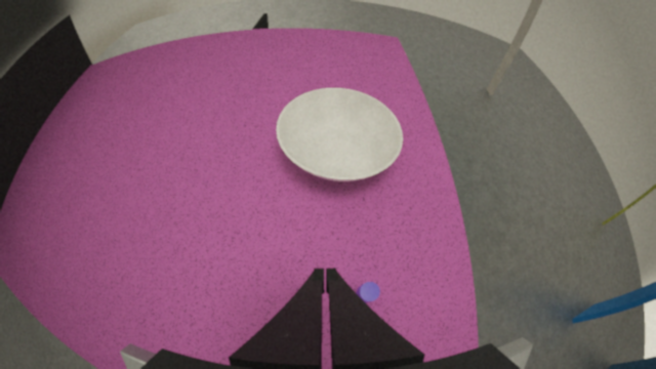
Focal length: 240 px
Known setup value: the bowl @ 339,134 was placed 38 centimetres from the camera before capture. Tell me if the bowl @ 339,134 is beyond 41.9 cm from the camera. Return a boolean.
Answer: false
